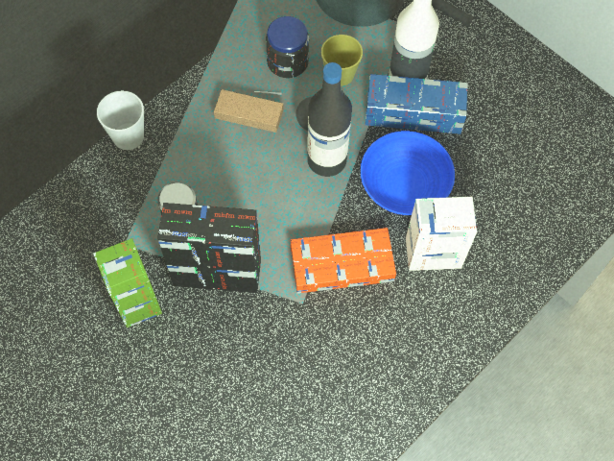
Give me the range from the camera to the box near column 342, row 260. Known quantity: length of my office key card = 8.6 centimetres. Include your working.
Real size: about 17.8 cm
Edges: (292, 266), (391, 254)
Size in pixels = sqrt((391 - 292)^2 + (266 - 254)^2) = 100 px
Focal length: about 940 px
Distance from the camera = focal length * real size / size in pixels = 940 * 17.8 / 100 = 167.3 cm
